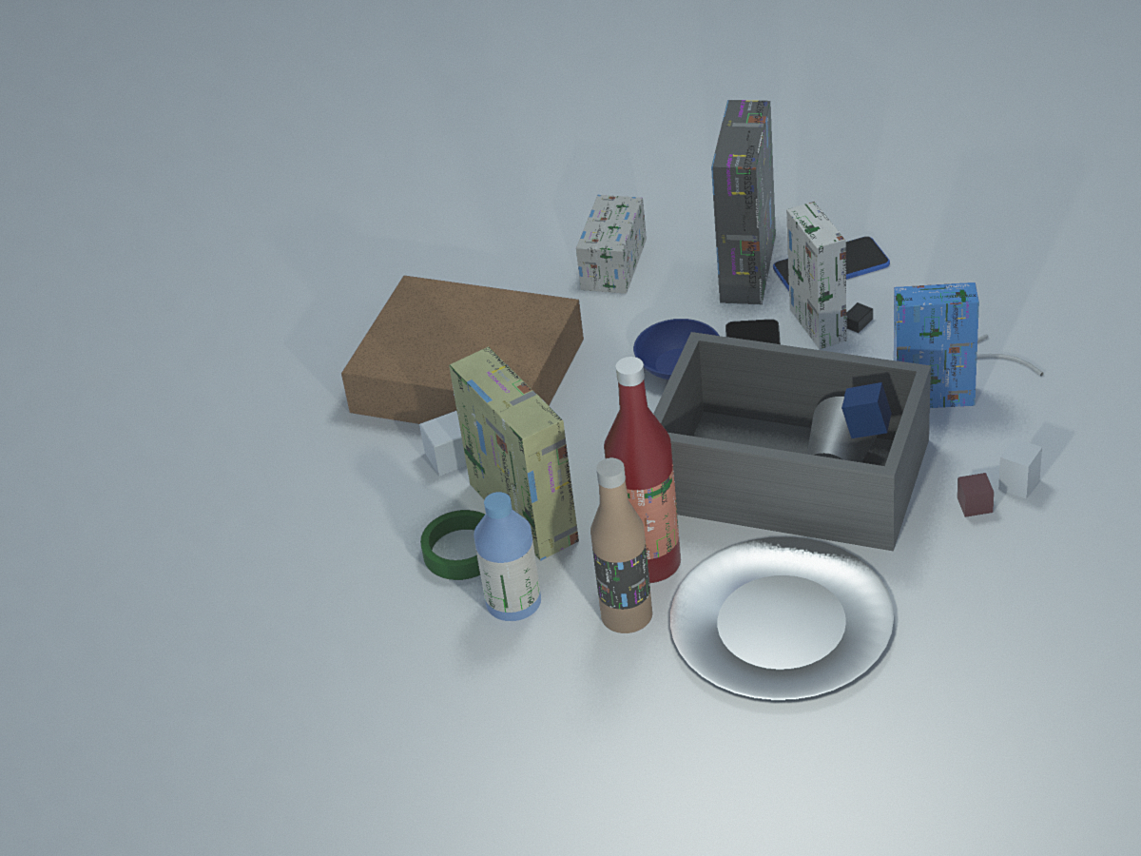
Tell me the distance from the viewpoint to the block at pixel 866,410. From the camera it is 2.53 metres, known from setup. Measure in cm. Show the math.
Distance from the camera ≈ 253.0 cm, as given
There's nothing to calculate: the depth is 253.0 cm.
